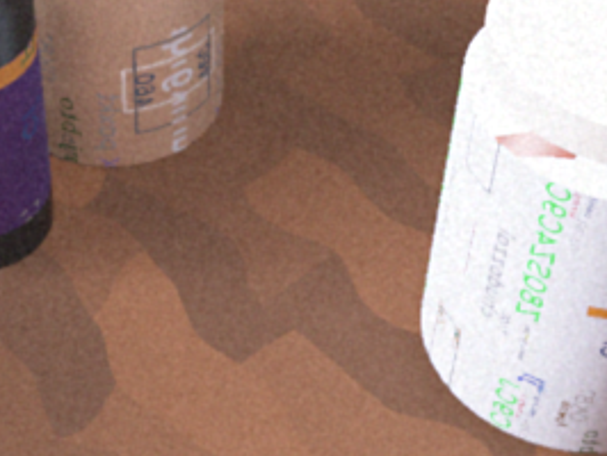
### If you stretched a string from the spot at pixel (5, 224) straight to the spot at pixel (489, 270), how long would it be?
15cm.

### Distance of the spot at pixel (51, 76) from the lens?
42cm.

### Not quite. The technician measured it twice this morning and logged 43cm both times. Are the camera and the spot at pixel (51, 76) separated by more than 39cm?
Yep.

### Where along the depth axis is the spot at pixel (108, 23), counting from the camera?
41cm.

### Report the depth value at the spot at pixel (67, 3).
41cm.

